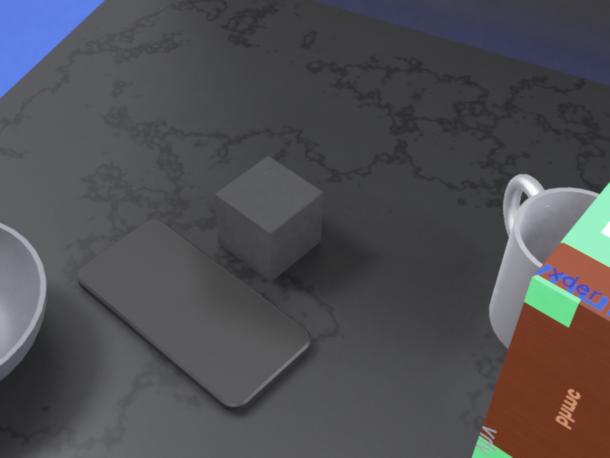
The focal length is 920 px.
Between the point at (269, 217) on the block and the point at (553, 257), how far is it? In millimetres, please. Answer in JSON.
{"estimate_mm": 325}
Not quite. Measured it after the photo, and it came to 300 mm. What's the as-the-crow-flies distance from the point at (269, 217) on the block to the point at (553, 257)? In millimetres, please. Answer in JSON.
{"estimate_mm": 300}
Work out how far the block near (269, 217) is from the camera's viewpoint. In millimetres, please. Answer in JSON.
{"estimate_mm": 511}
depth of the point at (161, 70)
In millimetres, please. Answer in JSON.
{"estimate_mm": 663}
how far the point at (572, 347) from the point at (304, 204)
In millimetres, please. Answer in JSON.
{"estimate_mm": 305}
